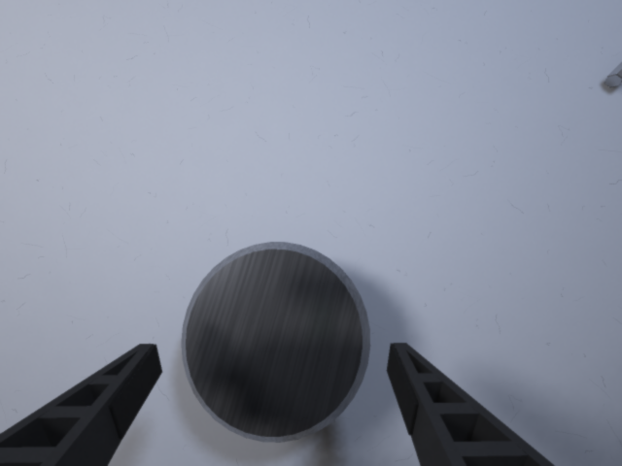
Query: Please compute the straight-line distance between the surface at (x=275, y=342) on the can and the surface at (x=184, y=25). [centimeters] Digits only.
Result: 22.1
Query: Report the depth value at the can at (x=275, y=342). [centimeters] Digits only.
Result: 11.8
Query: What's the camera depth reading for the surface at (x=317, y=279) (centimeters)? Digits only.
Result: 12.2
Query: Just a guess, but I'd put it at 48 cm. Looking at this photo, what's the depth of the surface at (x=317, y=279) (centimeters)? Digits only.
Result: 12.2
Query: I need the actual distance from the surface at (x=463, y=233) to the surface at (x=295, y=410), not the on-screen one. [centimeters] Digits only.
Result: 12.7
